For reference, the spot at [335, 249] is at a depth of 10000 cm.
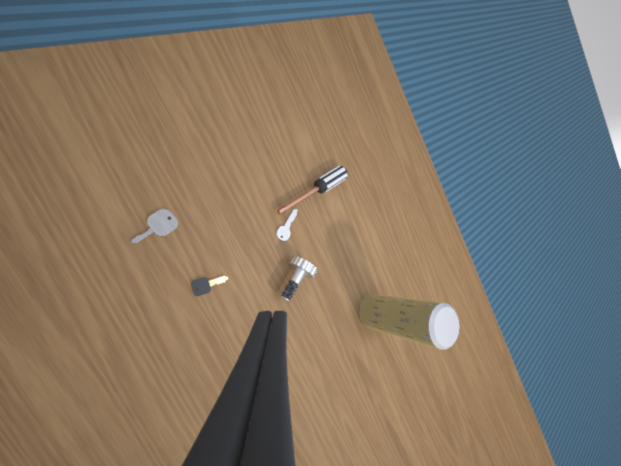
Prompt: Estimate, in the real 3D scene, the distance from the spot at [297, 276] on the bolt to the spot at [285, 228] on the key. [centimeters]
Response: 6.8 cm

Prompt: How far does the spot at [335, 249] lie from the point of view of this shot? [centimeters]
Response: About 42.3 cm, going by the photo. Is 10000 cm a typo?

